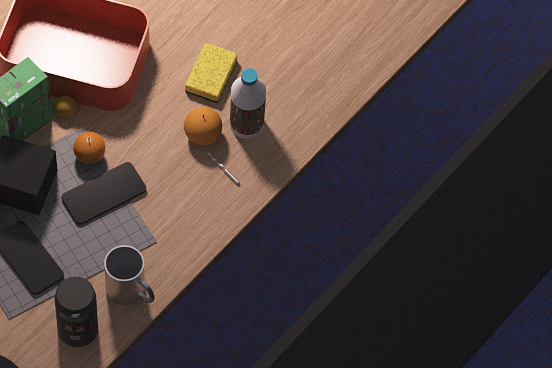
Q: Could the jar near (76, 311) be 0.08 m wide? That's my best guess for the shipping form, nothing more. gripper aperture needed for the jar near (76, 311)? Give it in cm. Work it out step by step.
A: Depth: about 428.0 cm
Edges: (56, 313), (97, 310)
Span in pixels = sqrt((97 - 56)^2 + (313 - 310)^2) = 41 px
Focal length: about 2440 px
True span = depth * span in pixels / focal length = 428.0 * 41 / 2440 = 7.2 cm
